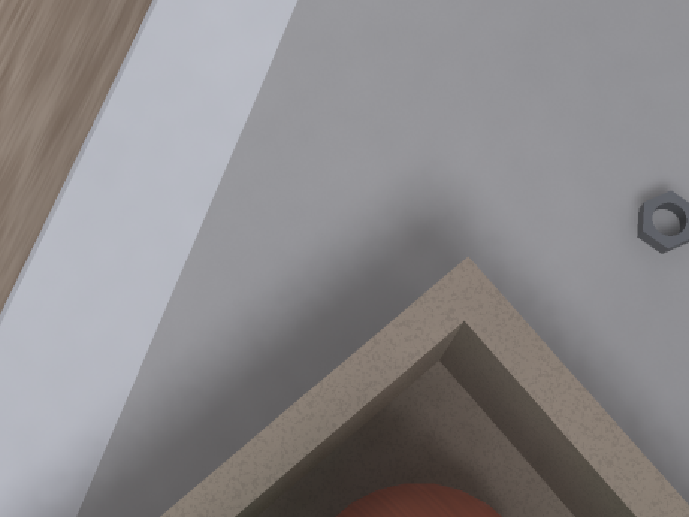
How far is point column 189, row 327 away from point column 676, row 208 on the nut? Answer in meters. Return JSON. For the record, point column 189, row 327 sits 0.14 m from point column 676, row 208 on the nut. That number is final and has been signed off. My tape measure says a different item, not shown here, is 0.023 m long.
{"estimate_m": 0.14}
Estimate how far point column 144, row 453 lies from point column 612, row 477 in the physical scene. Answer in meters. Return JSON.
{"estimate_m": 0.132}
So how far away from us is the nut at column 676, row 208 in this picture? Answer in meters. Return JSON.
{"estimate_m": 0.449}
